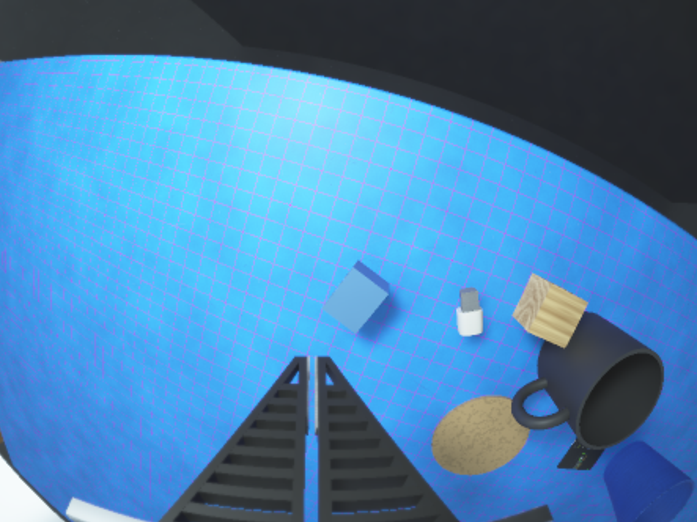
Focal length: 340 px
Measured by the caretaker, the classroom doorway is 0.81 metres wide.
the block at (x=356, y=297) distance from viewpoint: 0.23 metres
